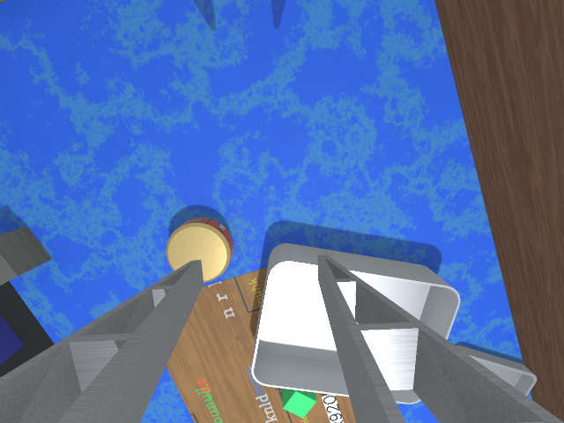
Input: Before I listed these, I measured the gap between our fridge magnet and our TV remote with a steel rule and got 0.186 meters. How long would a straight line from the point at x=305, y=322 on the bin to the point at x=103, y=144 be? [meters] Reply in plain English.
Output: Straight-line distance, the point at x=305, y=322 on the bin to the point at x=103, y=144: 0.381 meters.
